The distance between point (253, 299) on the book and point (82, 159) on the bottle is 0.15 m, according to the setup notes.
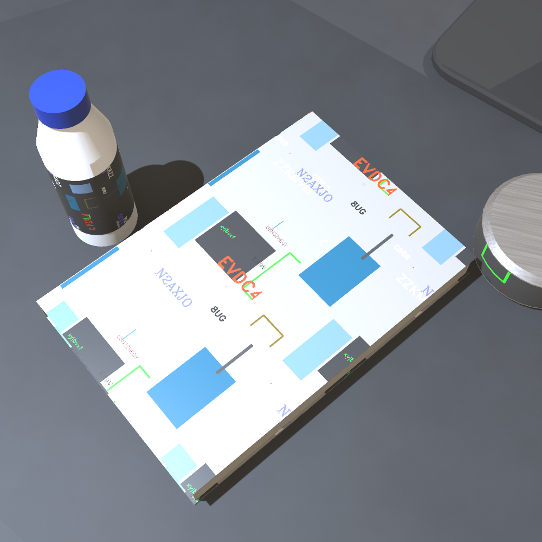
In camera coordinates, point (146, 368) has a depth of 0.52 m.
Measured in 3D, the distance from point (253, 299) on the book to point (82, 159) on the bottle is 0.15 m.
